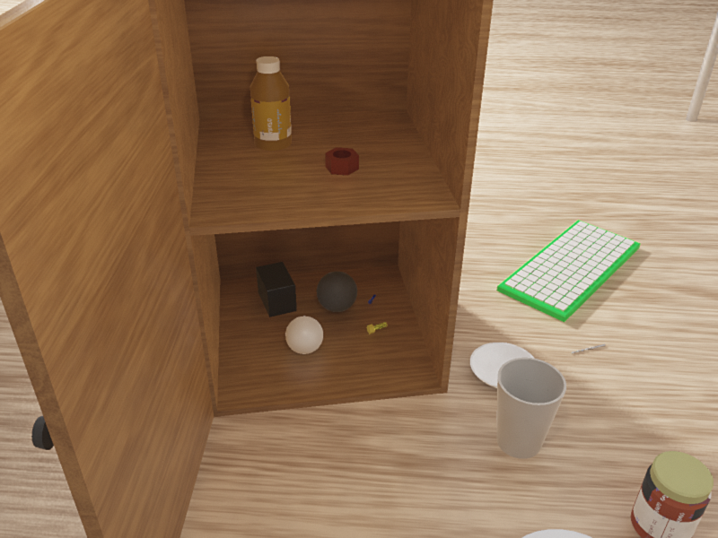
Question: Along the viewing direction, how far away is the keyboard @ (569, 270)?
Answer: 1.228 m

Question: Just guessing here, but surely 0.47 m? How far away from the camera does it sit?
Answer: 1.228 m

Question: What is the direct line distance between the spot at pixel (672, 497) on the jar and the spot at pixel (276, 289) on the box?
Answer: 0.622 m

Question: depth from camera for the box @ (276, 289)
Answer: 1.091 m

